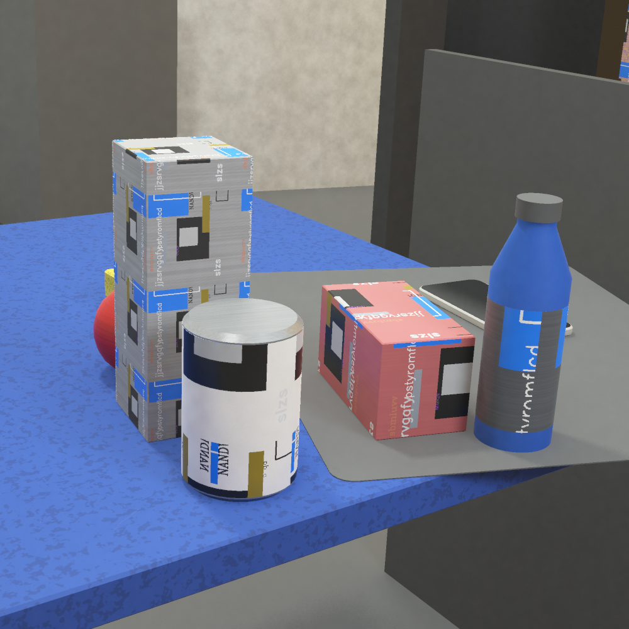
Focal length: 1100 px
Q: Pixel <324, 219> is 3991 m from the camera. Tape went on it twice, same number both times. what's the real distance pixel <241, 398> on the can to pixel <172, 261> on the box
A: 115 mm.
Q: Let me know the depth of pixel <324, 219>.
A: Roughly 3991 mm. The 3991 m figure must have the wrong number or unit.
